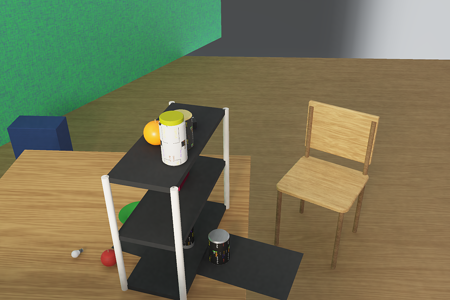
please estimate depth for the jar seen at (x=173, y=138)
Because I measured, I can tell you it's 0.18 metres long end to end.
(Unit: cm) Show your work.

Real span ≈ 18.0 cm (given)
Endpoints: (170, 110), (175, 165)
Span in pixels = √((175 − 170)² + (165 − 110)²) = 55 px
Focal length ≈ 460 px
Distance = focal length × real span ÷ span in pixels = 460 × 18.0 ÷ 55 = 150.5 cm
